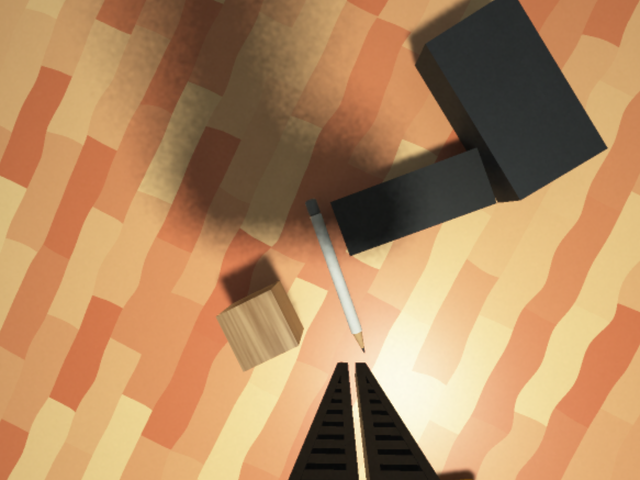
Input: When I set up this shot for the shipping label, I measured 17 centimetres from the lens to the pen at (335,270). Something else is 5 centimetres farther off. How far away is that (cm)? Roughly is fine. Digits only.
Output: 22
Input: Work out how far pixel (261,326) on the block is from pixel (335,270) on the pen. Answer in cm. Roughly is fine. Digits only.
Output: 4
